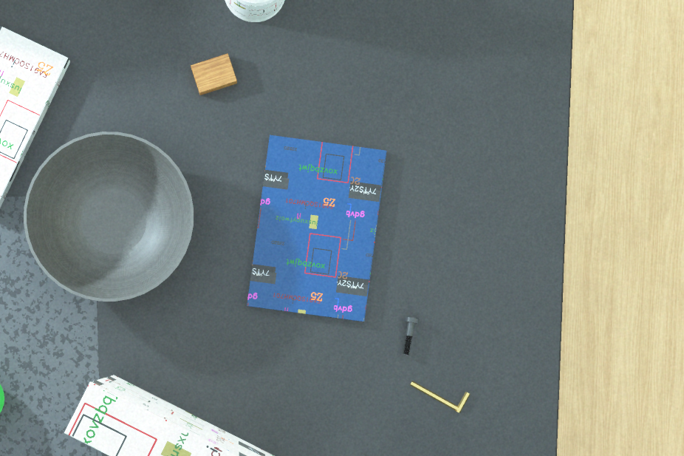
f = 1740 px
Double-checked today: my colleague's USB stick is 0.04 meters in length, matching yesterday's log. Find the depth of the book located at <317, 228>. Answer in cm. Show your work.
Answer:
Actual size ≈ 18.4 cm
Opposite edges: (305, 313), (328, 143)
Apparent size = sqrt((328 - 305)^2 + (313 - 143)^2) = 172 px
Depth = focal length * actual size / apparent size = 1740 * 18.4 / 172 = 186.1 cm
